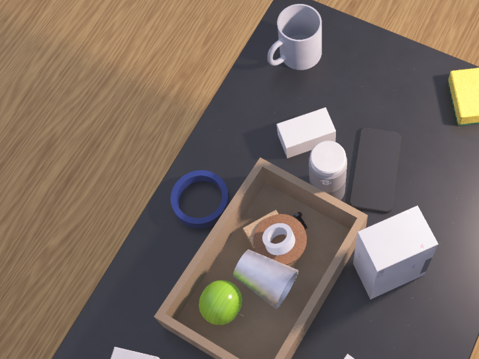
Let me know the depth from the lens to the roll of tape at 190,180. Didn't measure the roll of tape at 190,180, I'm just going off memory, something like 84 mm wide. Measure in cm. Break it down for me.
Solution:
Real size ≈ 9.7 cm
Opposite edges: (176, 182), (222, 213)
Apparent size = √((222 − 176)² + (213 − 182)²) = 55 px
Focal length ≈ 770 px
Distance from the camera = focal length × real size ÷ apparent size = 770 × 9.7 ÷ 55 = 135.8 cm
